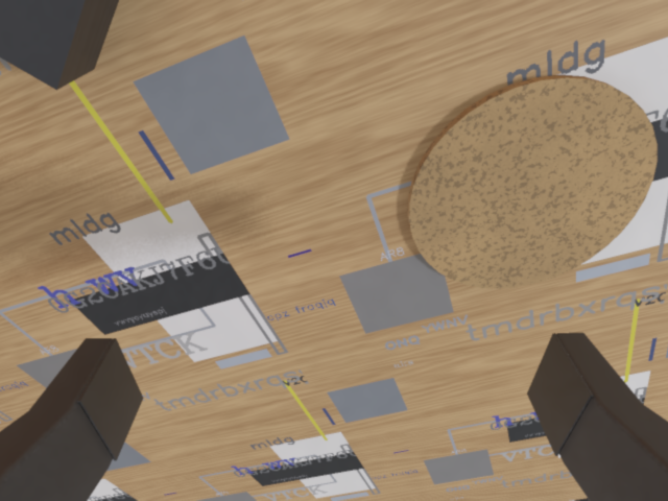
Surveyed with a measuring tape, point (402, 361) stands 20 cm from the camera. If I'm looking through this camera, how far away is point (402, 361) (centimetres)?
20
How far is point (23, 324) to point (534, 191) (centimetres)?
21.7
